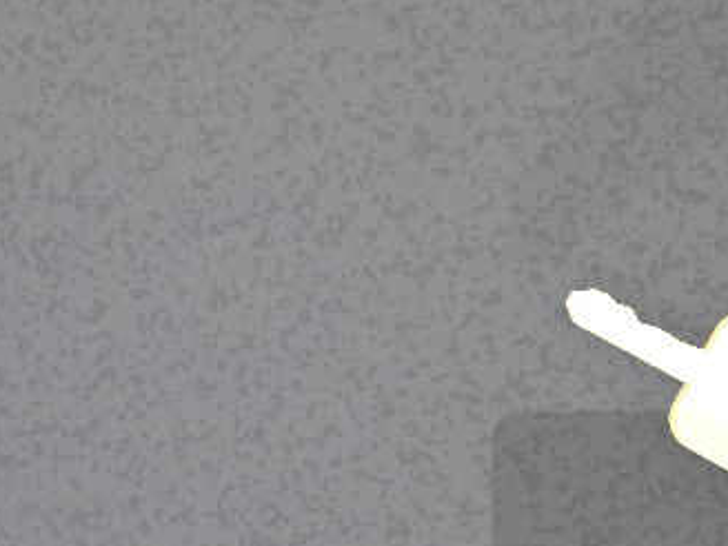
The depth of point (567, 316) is 17.5 cm.
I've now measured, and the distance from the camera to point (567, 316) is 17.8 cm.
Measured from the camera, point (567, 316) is 17.8 cm away.
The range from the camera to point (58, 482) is 17.9 cm.
